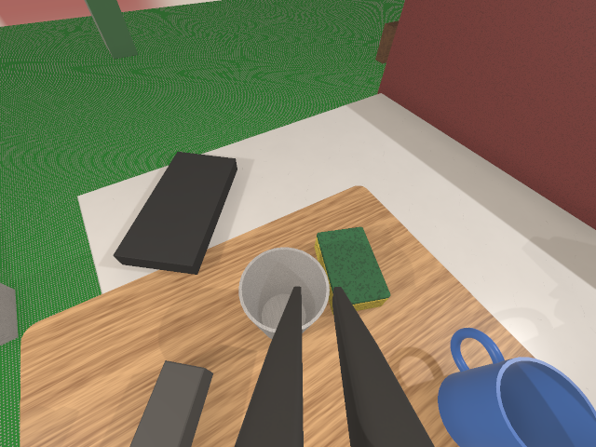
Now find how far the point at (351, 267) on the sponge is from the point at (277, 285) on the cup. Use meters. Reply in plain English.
Roughly 0.1 meters.
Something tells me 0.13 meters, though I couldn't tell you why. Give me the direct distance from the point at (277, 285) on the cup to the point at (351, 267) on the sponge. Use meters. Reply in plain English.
approx 0.1 meters
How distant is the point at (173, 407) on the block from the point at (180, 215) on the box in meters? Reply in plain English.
Just about 0.24 meters.
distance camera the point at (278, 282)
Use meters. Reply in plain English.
Roughly 0.33 meters.
